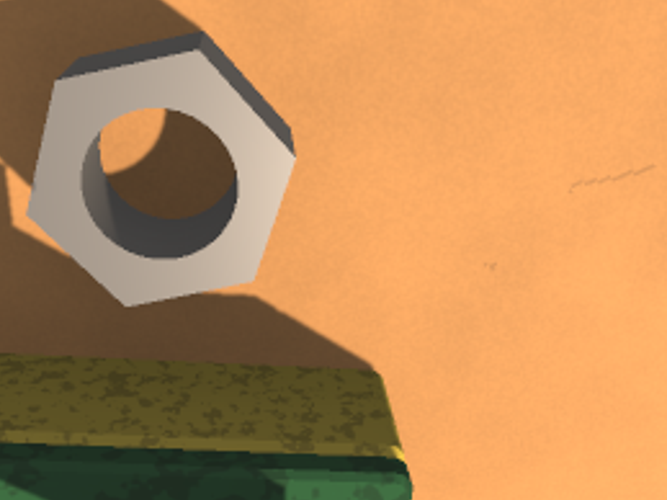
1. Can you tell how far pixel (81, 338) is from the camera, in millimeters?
Approx. 145 millimetres.
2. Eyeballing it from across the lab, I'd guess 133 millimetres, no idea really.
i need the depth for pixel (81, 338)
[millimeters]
Approx. 145 millimetres.
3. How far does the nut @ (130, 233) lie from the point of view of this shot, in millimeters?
Approx. 129 millimetres.
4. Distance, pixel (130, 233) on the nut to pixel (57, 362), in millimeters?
Approx. 29 millimetres.
